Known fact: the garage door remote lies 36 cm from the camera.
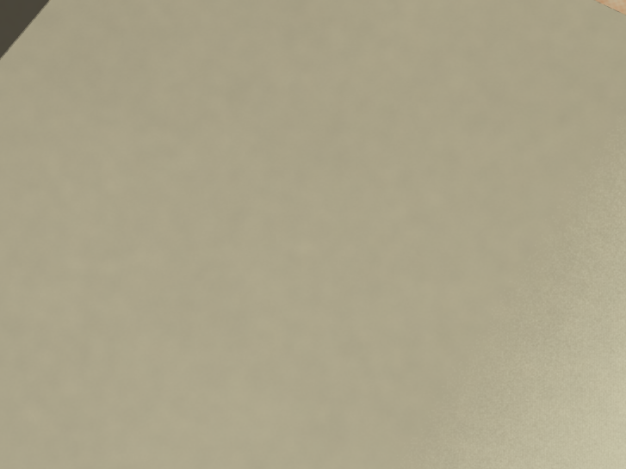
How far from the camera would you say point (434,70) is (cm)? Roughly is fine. approx. 76 cm
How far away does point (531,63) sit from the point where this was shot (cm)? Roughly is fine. approx. 76 cm
